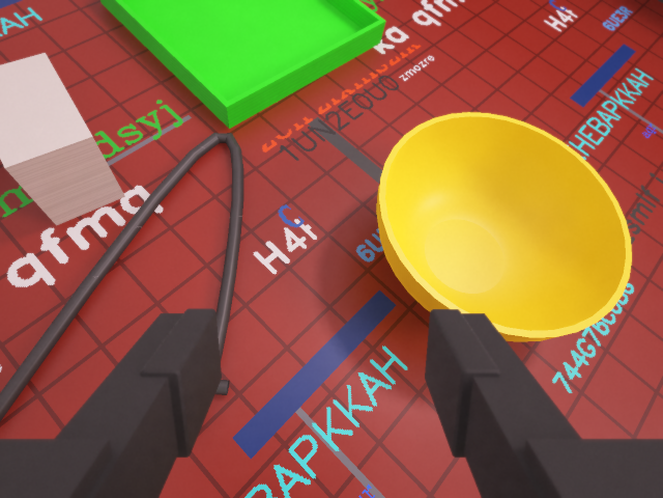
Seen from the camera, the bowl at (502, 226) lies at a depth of 25.4 cm.
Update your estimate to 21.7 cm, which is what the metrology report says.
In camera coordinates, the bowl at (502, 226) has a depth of 21.7 cm.
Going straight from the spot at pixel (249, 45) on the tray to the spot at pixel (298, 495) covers 24.1 cm.
